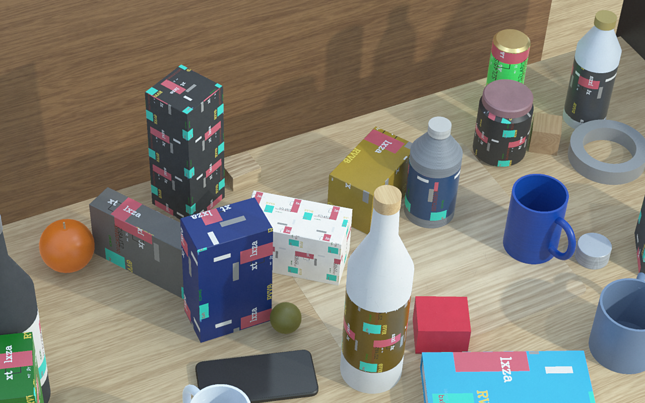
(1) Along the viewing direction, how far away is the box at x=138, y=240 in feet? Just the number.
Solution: 5.9
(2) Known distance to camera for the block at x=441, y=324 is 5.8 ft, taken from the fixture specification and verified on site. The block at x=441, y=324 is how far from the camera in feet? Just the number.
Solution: 5.8
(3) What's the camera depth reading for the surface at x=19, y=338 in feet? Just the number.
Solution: 5.2
